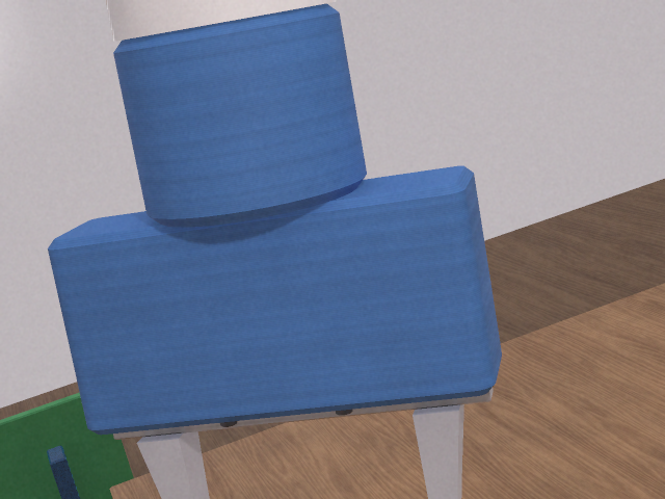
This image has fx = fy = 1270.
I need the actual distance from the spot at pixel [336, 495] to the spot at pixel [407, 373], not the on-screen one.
59.3 centimeters

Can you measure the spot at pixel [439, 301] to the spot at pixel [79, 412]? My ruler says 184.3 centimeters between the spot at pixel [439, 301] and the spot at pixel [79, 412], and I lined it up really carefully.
184.3 centimeters

